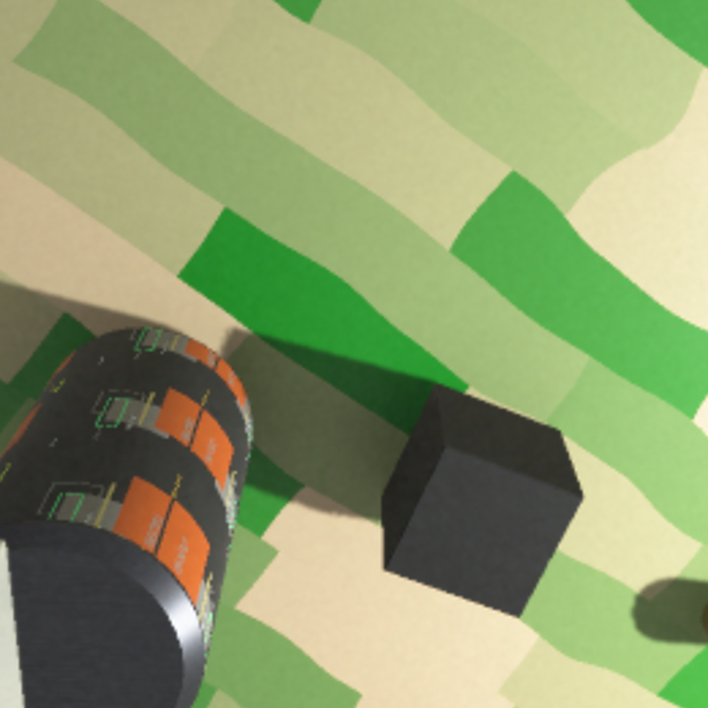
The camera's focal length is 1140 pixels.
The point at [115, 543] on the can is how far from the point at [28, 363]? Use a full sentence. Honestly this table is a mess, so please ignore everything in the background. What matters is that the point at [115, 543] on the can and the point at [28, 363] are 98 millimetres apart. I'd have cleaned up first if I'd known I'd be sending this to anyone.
The vector from the point at [115, 543] on the can to the point at [28, 363] has a length of 98 millimetres.
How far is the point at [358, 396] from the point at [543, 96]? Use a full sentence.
A string stretched from the point at [358, 396] to the point at [543, 96] would measure 83 millimetres.
